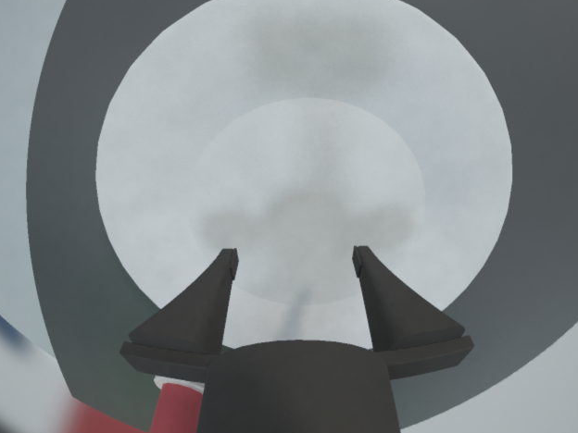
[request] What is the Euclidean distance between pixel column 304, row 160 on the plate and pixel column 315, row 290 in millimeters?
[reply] 101 millimeters
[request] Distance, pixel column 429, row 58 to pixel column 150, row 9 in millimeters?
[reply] 144 millimeters
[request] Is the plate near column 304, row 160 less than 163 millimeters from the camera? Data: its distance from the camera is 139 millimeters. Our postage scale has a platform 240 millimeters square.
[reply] Yes
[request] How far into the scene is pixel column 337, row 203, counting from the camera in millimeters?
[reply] 152 millimeters
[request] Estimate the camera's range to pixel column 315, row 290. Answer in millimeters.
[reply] 191 millimeters
